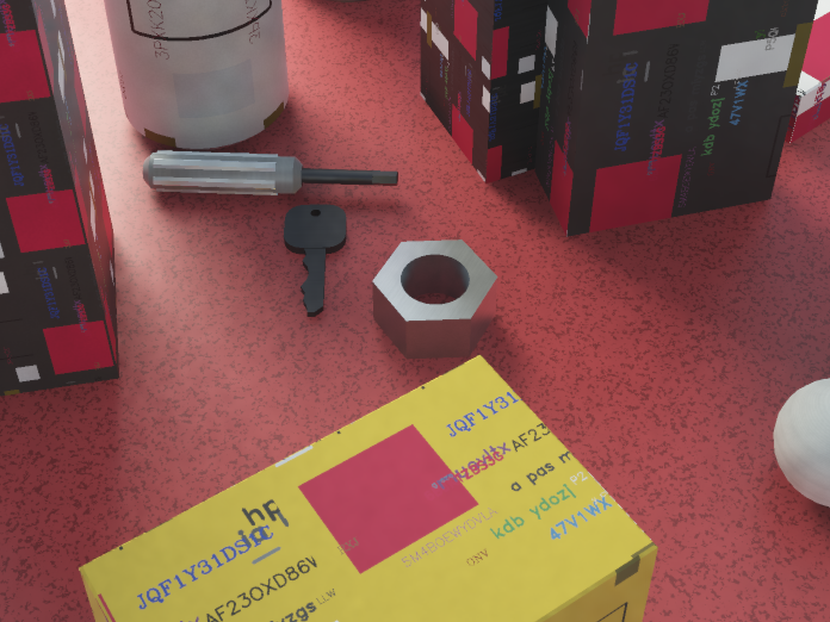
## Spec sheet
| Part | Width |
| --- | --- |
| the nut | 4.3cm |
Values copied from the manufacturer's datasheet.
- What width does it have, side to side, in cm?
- 4.3cm
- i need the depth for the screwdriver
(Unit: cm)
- 52cm
